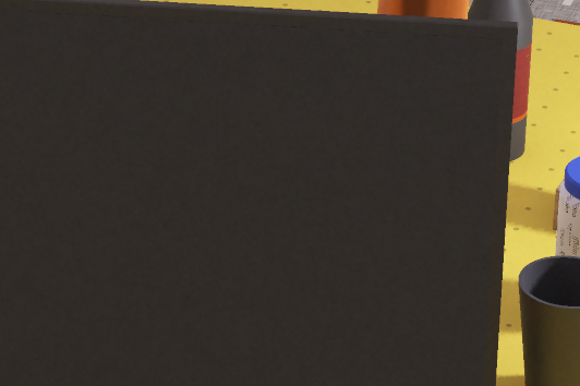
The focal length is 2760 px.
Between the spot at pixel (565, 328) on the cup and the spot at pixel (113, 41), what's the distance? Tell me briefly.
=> About 1.8 feet, straight-line.
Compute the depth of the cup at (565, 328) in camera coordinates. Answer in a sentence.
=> It's 7.1 feet away.
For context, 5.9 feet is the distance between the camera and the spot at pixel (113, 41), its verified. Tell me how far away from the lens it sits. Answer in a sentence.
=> No need to estimate: it's 5.9 feet.
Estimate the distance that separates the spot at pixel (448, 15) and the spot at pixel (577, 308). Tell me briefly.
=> 0.9 feet
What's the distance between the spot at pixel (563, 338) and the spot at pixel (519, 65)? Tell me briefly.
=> Straight line: 1.4 feet.
